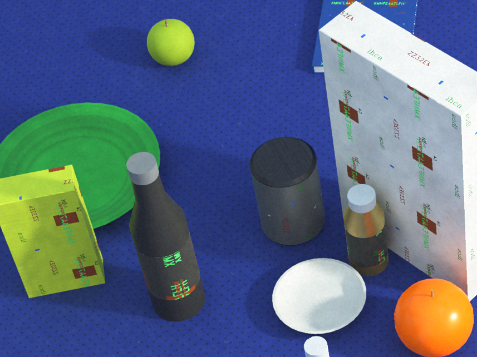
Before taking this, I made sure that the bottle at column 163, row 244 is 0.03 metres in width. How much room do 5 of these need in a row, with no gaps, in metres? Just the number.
0.15
